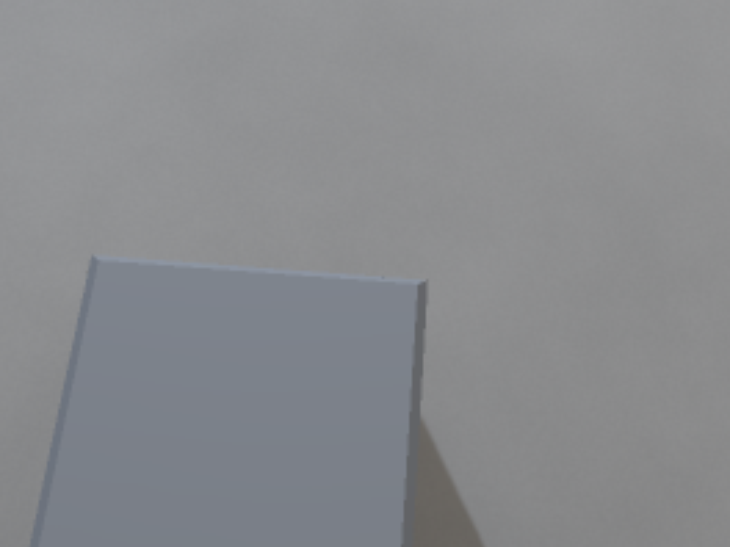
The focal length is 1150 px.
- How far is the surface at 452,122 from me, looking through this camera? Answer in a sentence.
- The distance between the lens and the surface at 452,122 is 20.6 cm.
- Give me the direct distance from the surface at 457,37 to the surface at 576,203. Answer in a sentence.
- From the surface at 457,37 to the surface at 576,203 it is 4.1 cm.
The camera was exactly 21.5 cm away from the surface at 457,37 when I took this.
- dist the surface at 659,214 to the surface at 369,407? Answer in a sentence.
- The vector from the surface at 659,214 to the surface at 369,407 has a length of 8.4 cm.
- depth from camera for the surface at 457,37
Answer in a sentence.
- The range from the camera to the surface at 457,37 is 21.5 cm.
